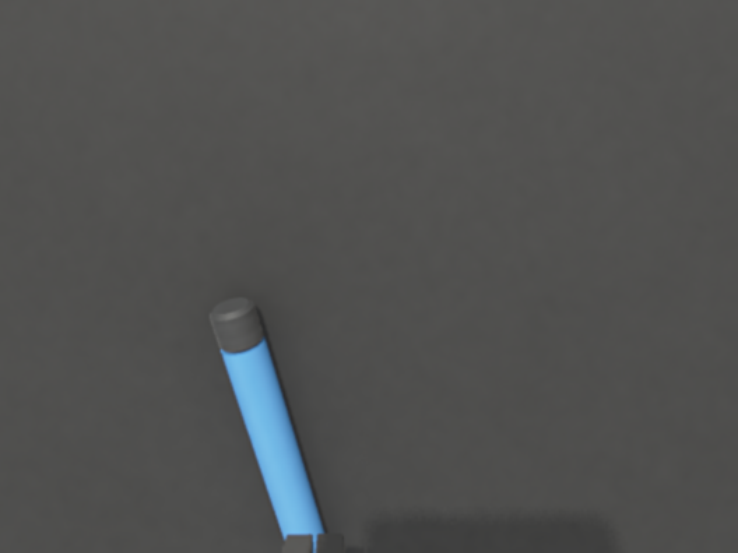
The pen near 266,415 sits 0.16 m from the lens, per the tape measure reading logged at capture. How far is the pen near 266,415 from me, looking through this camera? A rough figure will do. 0.16 m.
